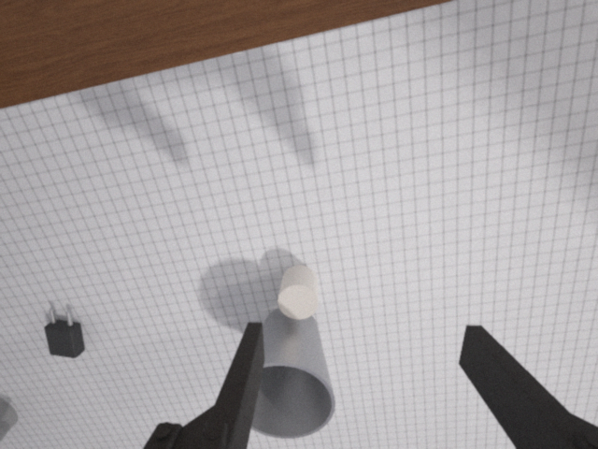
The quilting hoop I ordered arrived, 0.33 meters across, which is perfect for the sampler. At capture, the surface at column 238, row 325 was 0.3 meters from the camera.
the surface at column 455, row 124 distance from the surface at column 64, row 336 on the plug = 0.45 meters.
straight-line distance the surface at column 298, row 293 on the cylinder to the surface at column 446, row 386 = 0.23 meters.
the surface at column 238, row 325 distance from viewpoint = 0.3 meters.
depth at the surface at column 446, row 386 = 0.32 meters.
